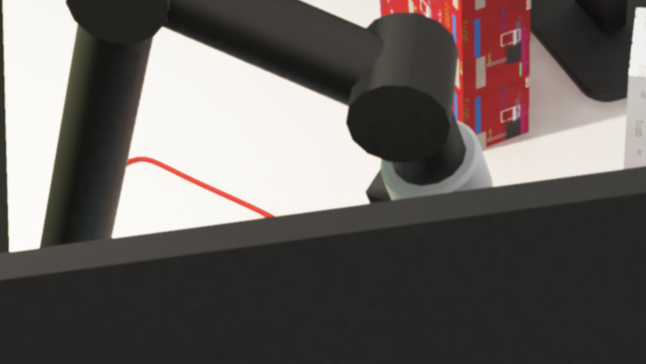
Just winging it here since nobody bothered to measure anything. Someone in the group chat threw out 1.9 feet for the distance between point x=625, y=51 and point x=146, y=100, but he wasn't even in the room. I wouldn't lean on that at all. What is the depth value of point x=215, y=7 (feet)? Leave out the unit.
4.1
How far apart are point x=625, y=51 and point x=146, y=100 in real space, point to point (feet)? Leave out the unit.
1.5
